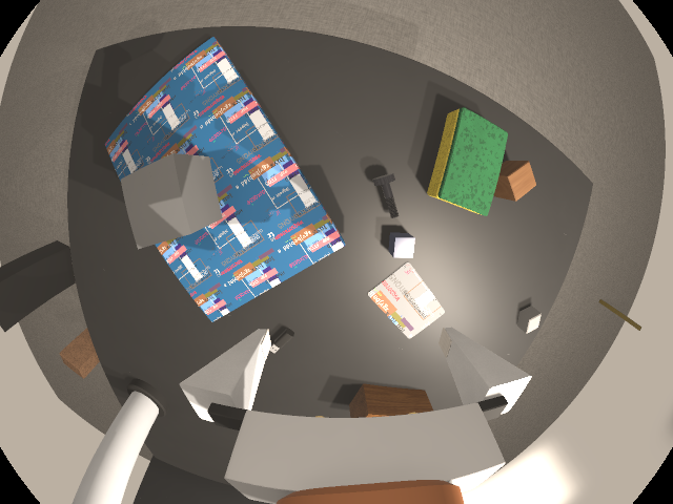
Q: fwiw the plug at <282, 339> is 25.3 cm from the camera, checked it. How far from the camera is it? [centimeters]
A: You said it's 25.3 cm.
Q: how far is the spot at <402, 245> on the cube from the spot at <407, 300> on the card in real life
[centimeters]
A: 7.5 cm
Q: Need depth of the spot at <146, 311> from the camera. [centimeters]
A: It's 24.9 cm away.
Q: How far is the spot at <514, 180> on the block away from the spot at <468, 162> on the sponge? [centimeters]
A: It comes to 5.5 cm.
